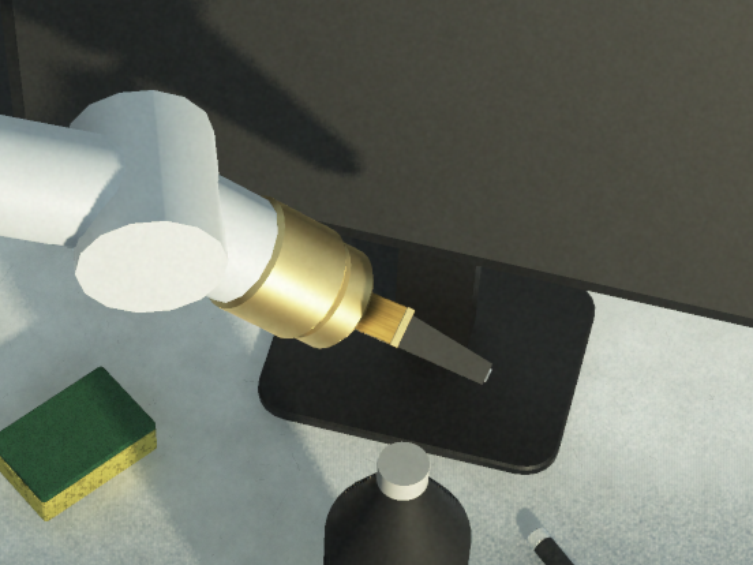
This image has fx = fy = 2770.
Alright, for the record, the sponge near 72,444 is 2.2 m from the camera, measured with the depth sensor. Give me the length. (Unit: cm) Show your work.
Distance from the camera ≈ 220.0 cm, as given
Endpoints: (12, 484), (135, 401)
Size in pixels = √((135 − 12)² + (484 − 401)²) = 148 px
Real size = distance from the camera × size in pixels / focal length = 220.0 × 148 / 2770 = 11.8 cm
